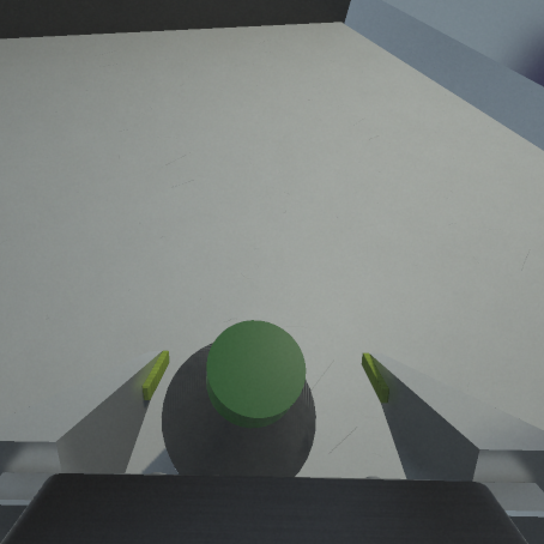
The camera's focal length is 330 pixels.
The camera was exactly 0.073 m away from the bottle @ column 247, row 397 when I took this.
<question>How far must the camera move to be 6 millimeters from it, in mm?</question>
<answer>67 millimeters</answer>
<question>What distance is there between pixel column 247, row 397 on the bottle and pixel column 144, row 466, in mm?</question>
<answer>140 millimeters</answer>
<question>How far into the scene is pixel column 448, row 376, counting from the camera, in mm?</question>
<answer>236 millimeters</answer>
